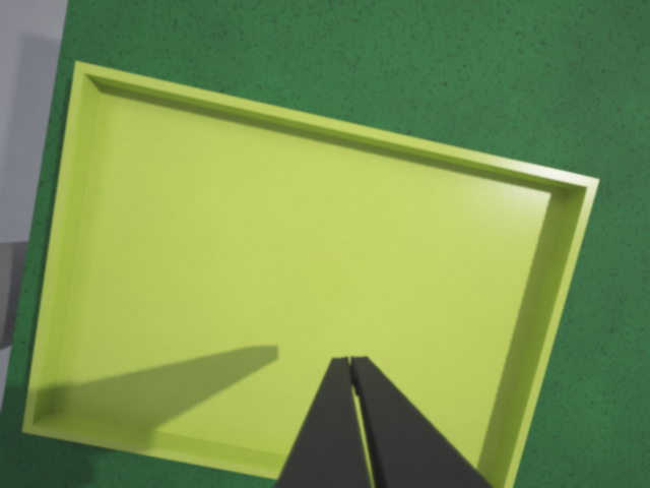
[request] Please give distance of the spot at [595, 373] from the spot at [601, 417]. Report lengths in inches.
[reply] About 1.1 inches, straight-line.
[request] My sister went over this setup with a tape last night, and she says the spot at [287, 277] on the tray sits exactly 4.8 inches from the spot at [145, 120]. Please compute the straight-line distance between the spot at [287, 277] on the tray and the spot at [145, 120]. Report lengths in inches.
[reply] You said it's 4.8 inches.
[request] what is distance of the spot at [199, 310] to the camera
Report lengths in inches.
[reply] The depth is 7.5 inches.
